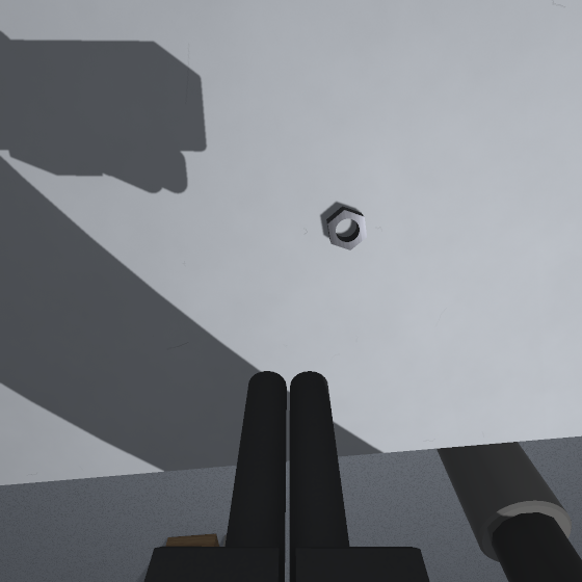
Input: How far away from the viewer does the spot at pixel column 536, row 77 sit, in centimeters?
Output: 26.5
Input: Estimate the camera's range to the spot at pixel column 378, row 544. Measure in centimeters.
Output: 174.4
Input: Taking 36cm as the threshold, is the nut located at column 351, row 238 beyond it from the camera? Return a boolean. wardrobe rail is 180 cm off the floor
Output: False
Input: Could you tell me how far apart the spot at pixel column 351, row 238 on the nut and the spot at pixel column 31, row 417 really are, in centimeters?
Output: 32.3
